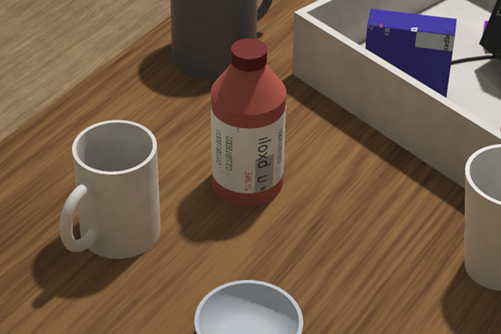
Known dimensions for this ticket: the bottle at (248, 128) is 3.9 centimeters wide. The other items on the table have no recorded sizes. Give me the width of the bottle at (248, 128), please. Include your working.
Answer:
Real size = 3.9 cm, as given
So the width is 3.9 cm.
